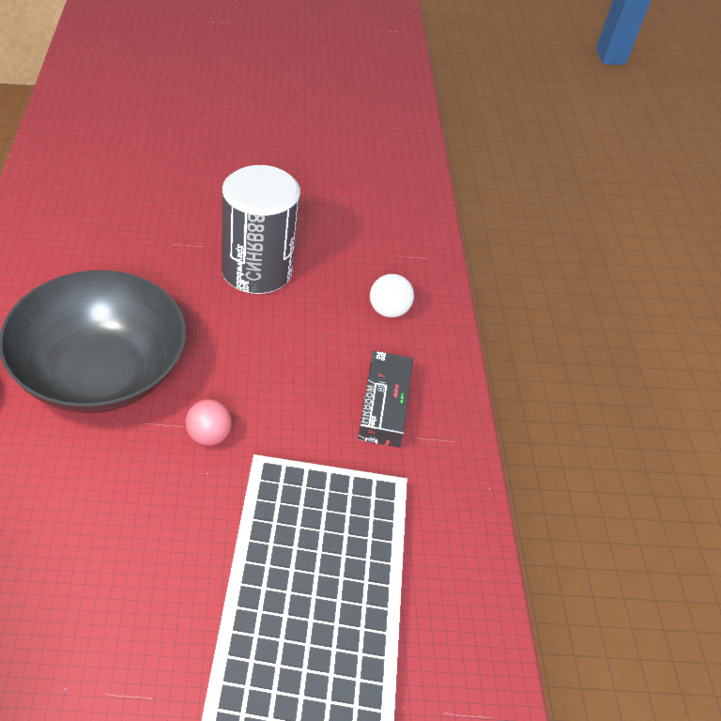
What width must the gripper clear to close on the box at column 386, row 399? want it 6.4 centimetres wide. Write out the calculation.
Depth: about 77.6 cm
Endpoints: (365, 395), (406, 402)
Span in pixels = sqrt((406 - 365)^2 + (402 - 395)^2) = 42 px
Focal length: about 880 px
Actual span = depth * span in pixels / focal length = 77.6 * 42 / 880 = 3.7 cm
